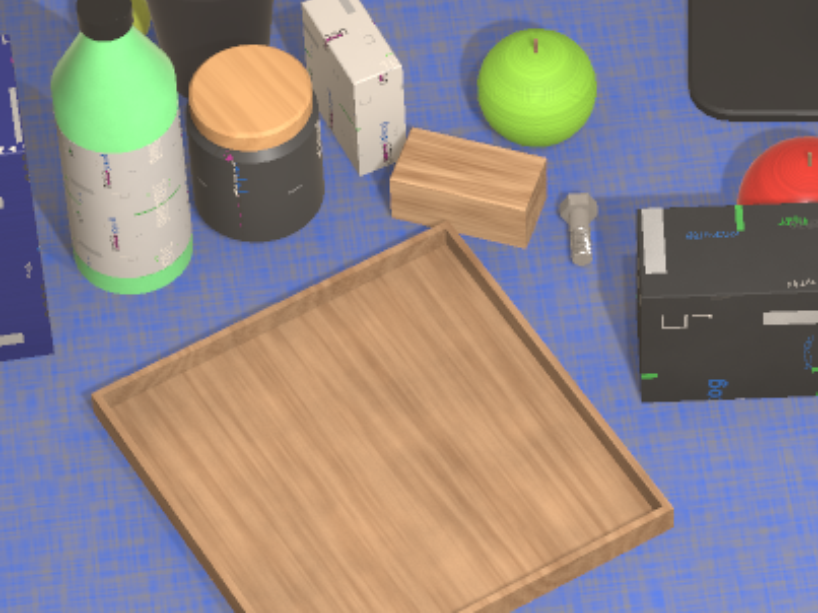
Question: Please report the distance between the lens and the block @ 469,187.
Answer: It's roughly 9.7 ft from the lens.

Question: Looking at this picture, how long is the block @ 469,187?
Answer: About 0.3 ft, I think.

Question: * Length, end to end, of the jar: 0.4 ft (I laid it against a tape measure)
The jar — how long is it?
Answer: 0.4 ft end to end.

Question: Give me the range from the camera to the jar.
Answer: 10.3 ft.

